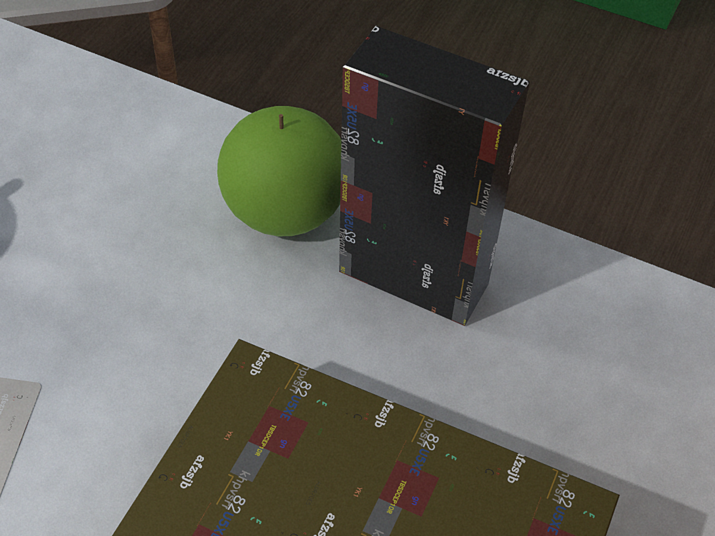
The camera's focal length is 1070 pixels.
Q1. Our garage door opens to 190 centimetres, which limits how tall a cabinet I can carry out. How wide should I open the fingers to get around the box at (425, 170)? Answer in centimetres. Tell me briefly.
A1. About 9 centimetres.

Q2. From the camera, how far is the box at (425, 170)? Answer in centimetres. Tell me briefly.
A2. Looks like 56 centimetres.

